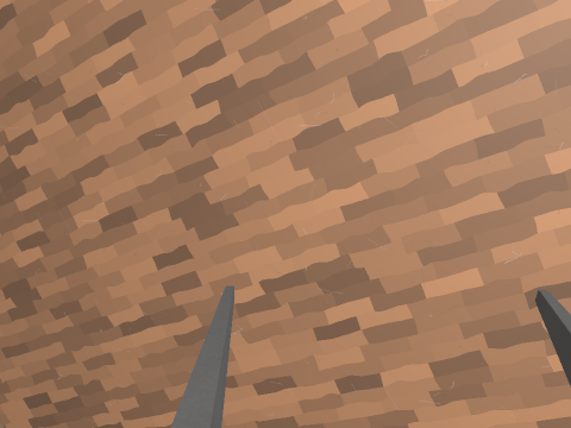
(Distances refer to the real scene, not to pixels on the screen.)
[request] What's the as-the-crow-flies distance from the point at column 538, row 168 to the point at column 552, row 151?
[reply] About 1 centimeter.
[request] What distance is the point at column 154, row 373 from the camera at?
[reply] About 40.3 centimeters.
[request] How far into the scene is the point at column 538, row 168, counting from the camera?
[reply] About 27.4 centimeters.
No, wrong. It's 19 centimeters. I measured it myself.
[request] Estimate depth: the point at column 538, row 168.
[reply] 19 centimeters.
